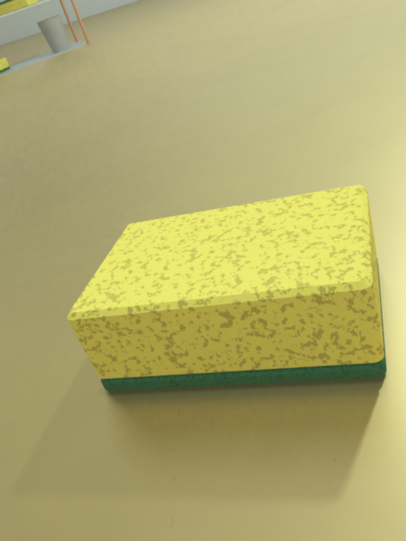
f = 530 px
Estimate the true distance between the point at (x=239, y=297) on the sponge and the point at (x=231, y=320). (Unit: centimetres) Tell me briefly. ~1 cm
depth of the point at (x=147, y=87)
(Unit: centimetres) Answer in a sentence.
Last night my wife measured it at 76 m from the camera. About 76.4 cm, going by the photo. Is 76 m a typo?
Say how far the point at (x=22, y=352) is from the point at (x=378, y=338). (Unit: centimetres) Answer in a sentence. That's roughly 17.3 cm.
